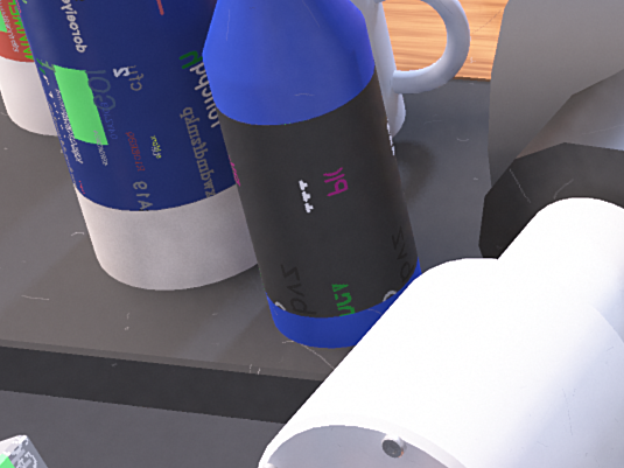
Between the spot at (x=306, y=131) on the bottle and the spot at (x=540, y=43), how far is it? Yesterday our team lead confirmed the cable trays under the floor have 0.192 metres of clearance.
roughly 0.268 metres
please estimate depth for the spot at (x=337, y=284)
roughly 0.886 metres
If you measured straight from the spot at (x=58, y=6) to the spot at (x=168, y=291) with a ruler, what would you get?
roughly 0.136 metres
